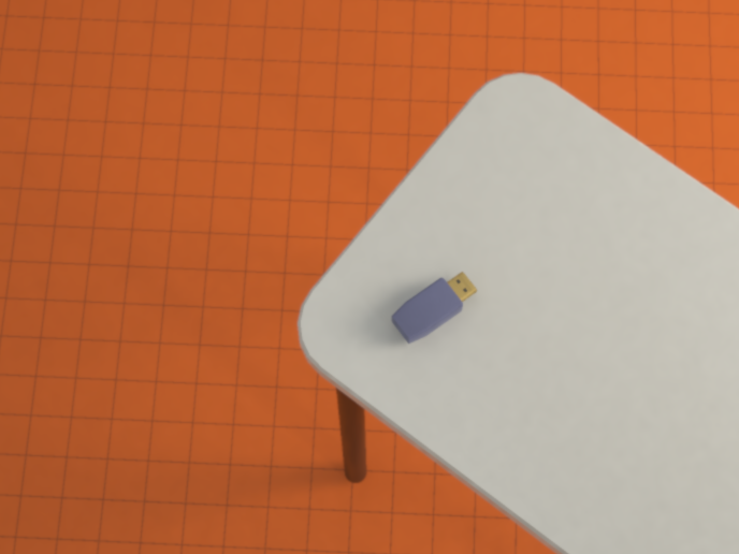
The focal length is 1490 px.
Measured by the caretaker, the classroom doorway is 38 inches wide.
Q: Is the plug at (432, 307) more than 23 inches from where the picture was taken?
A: No.
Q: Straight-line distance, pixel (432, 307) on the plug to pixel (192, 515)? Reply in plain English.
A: Taking depth into account, pixel (432, 307) on the plug and pixel (192, 515) are 9 inches apart.
